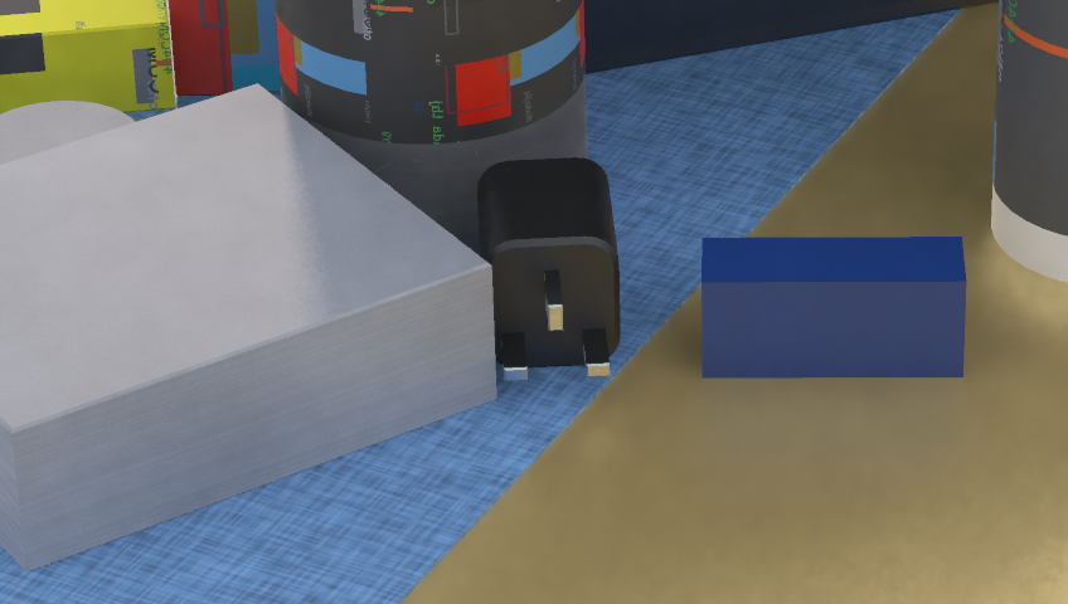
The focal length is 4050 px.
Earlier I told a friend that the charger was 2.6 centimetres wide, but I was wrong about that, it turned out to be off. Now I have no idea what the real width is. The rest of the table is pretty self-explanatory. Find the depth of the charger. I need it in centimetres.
approx. 108.5 centimetres
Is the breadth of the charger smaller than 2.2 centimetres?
no
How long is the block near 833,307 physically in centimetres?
approx. 7 centimetres
